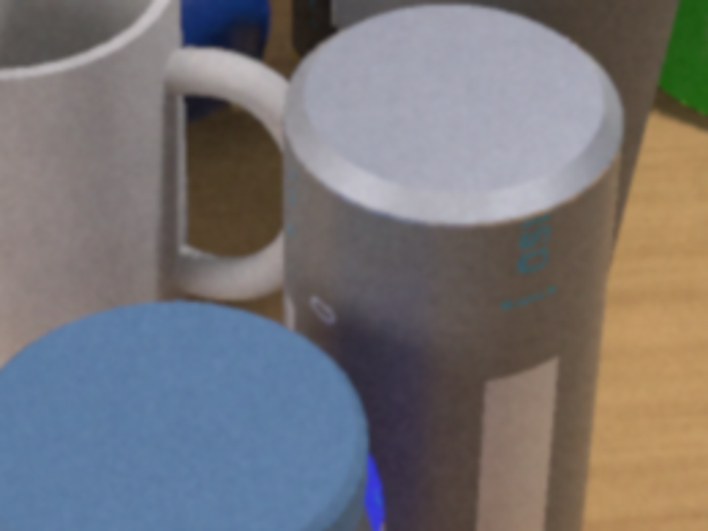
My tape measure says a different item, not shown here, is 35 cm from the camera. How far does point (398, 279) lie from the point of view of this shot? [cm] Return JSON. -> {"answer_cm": 52}
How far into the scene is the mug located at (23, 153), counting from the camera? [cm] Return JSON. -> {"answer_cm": 57.9}
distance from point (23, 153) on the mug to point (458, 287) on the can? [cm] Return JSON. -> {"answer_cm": 11.1}
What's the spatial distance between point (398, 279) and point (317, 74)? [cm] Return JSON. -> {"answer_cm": 4.5}
